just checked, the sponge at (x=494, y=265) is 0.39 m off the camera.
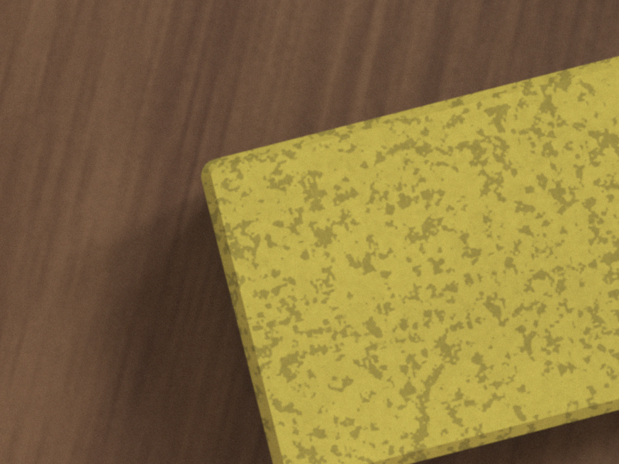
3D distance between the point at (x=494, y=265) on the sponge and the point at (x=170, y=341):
0.089 m
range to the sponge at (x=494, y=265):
0.39 m
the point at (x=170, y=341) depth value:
0.436 m
